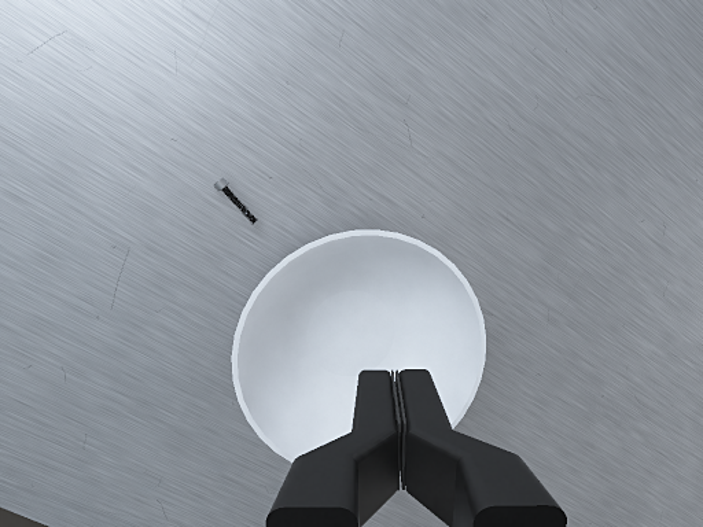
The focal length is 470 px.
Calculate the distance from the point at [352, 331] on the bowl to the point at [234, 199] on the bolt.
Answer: 0.11m.
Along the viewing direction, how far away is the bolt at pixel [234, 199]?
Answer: 0.274m.
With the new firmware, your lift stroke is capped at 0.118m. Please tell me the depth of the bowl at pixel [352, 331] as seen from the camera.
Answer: 0.303m.
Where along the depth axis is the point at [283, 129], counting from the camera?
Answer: 0.278m.
